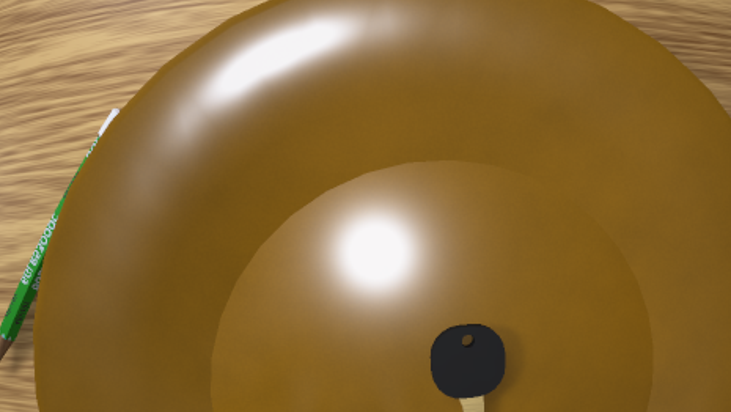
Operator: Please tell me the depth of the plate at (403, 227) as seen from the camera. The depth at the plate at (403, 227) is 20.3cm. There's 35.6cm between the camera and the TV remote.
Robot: The stated value is 20.3cm.
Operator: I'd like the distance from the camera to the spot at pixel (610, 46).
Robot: Depth: 18.3cm.
